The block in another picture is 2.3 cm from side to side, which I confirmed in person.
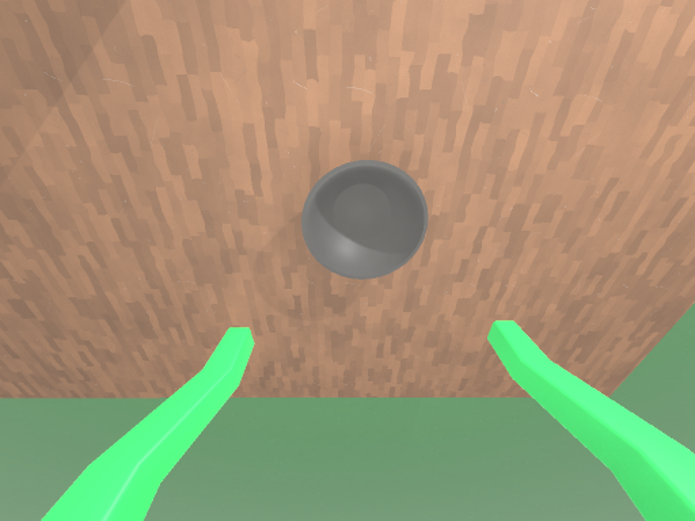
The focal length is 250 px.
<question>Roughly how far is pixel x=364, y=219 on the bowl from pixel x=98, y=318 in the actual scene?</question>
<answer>33.2 cm</answer>
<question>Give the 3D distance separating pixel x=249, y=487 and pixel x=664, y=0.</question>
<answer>304.3 cm</answer>
